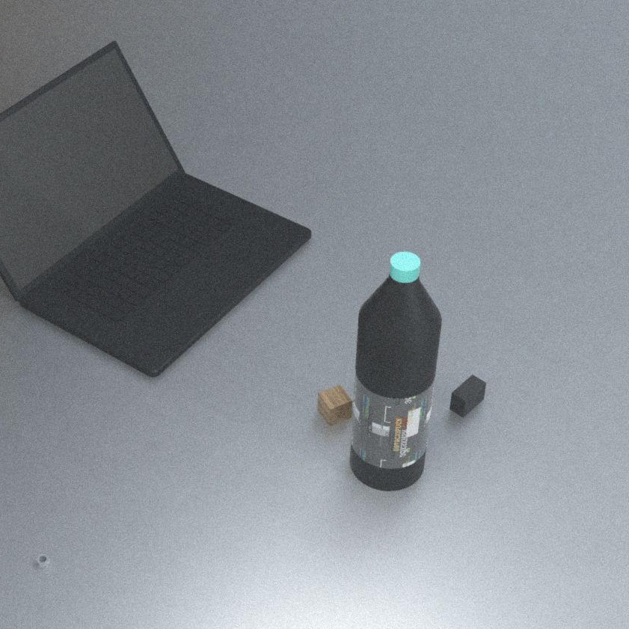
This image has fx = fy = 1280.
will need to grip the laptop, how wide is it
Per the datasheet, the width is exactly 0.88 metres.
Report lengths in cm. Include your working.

True size = 88.0 cm (your figure)
No estimate is needed, so the answer is 88.0 cm.
